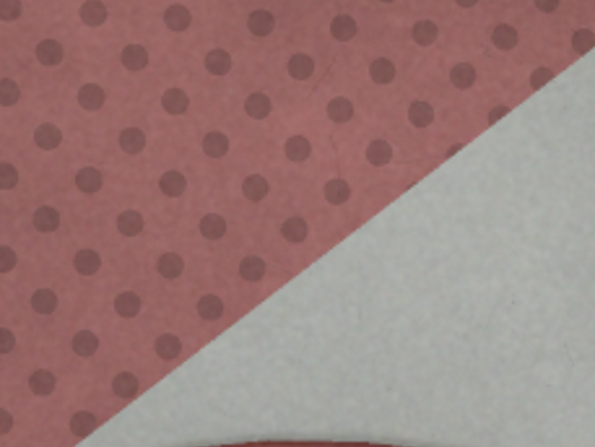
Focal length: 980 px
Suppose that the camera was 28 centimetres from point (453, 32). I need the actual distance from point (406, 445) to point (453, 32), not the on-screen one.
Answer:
Around 12 centimetres.
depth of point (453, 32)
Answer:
28 centimetres.
